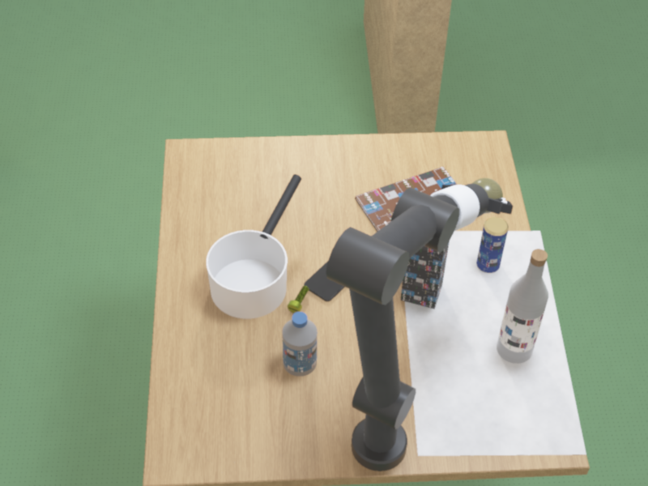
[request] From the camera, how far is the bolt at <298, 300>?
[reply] 7.3 feet.
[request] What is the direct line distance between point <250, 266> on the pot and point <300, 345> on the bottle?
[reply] 1.1 feet.
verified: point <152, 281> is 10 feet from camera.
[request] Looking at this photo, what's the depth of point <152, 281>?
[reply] 10 feet.
